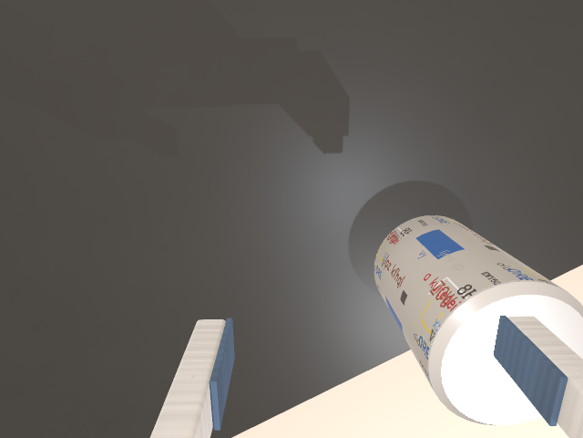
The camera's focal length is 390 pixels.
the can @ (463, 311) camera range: 16.2 cm
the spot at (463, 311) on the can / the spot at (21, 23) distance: 28 cm
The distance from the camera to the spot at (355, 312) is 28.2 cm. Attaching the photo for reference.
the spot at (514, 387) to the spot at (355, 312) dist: 12.3 cm
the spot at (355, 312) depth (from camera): 28.2 cm
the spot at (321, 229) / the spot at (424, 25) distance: 14 cm
